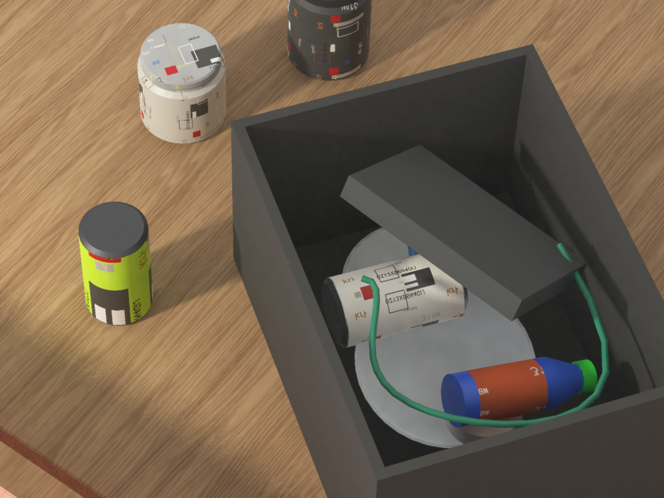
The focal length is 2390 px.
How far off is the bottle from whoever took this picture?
The depth is 2.13 metres.
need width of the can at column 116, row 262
It's about 0.06 metres across.
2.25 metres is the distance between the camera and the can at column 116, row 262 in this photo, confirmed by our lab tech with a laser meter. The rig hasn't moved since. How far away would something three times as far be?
Going by the figure you gave, it's 6.75 metres.
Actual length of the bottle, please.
0.15 metres.
